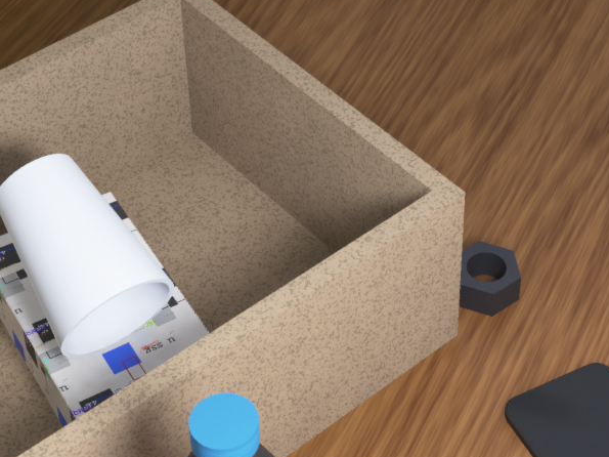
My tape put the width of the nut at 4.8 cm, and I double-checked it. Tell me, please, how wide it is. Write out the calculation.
Actual size = 4.8 cm (your figure)
Answer: 4.8 cm
